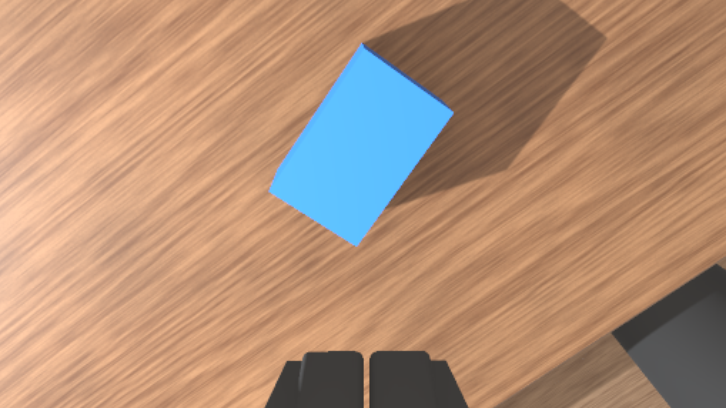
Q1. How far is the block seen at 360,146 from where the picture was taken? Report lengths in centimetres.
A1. 18.2 centimeters

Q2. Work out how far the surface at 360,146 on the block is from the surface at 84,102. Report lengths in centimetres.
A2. 8.7 centimeters

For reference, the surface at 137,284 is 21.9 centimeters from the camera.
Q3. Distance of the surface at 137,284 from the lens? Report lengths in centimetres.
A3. 21.9 centimeters

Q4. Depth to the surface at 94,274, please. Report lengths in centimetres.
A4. 21.8 centimeters

